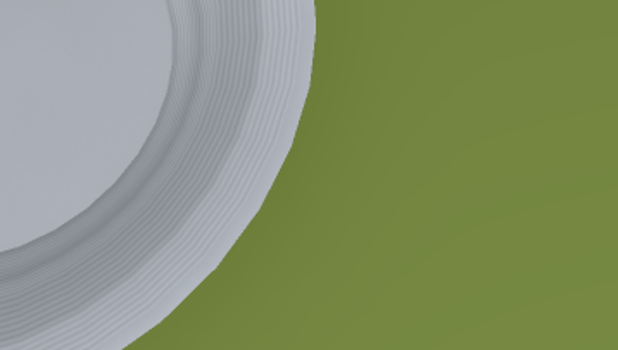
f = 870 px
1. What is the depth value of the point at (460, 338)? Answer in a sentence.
That's 17 cm.
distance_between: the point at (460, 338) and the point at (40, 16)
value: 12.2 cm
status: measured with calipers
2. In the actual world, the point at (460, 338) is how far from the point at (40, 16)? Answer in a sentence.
That's given as 12.2 cm.
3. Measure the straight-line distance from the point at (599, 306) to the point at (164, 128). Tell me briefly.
10 cm
